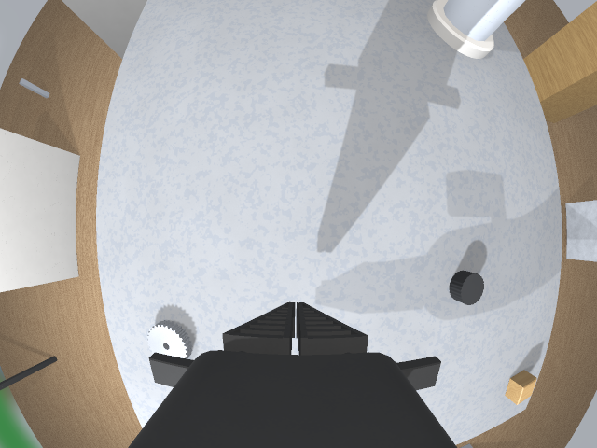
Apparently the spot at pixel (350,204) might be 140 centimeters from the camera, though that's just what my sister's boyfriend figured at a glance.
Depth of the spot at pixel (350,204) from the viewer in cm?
roughly 18.2 centimeters

